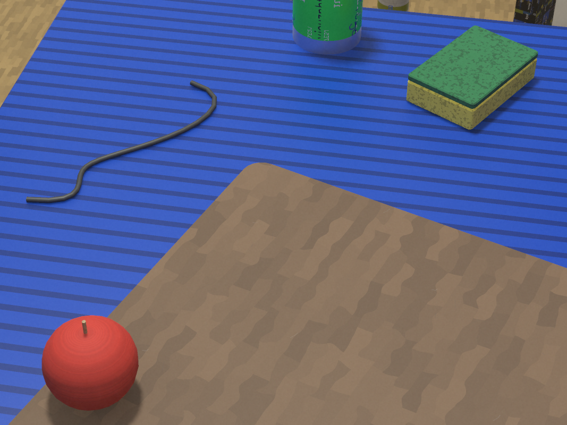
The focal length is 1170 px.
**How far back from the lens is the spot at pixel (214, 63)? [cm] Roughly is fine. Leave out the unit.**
108

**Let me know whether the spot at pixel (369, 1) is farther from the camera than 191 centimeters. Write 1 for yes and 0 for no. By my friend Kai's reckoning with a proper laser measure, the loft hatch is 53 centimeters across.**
1.

